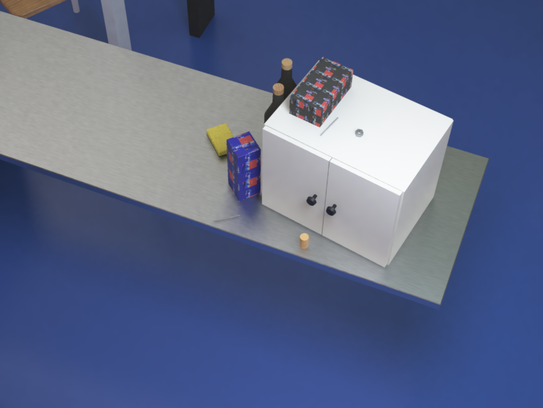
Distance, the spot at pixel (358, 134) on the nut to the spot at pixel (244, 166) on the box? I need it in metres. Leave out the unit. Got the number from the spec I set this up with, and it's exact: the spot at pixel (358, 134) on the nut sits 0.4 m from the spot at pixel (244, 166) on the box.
0.4
